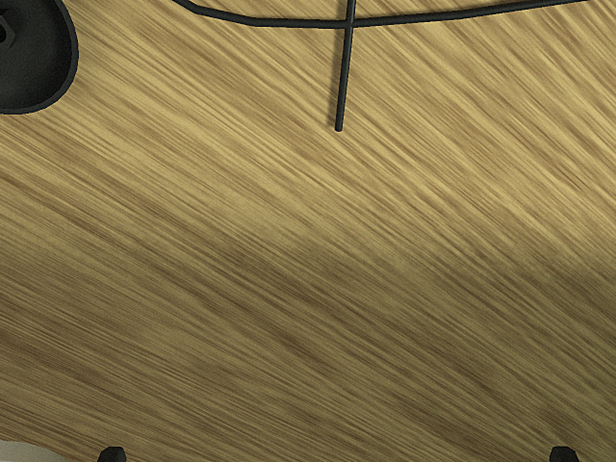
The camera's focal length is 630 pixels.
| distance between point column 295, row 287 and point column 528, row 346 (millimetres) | 164 |
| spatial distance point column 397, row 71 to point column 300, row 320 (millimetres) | 179 |
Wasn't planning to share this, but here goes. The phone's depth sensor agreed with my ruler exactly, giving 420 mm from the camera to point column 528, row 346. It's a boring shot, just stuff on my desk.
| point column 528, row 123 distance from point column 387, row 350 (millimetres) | 183 |
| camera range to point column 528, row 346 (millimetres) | 420 |
